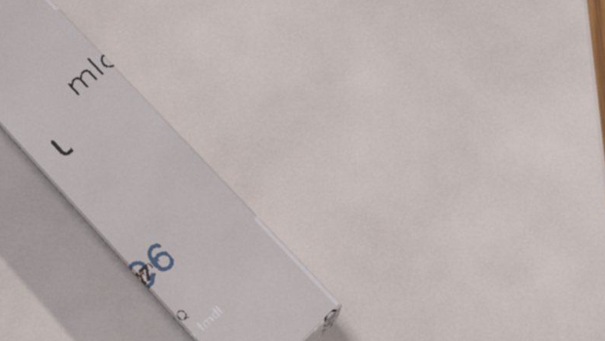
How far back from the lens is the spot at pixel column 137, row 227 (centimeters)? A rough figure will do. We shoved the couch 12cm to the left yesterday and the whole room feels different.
The camera depth at the spot at pixel column 137, row 227 is 33cm.

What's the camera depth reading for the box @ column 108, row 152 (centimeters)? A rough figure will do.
Along the camera's viewing axis, the box @ column 108, row 152 is 34cm out.

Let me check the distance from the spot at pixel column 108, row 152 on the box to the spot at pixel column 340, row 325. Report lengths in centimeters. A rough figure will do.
The straight-line distance between the spot at pixel column 108, row 152 on the box and the spot at pixel column 340, row 325 is 10cm.

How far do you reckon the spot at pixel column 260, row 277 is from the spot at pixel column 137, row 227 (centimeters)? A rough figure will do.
Taking depth into account, the spot at pixel column 260, row 277 and the spot at pixel column 137, row 227 are 4cm apart.

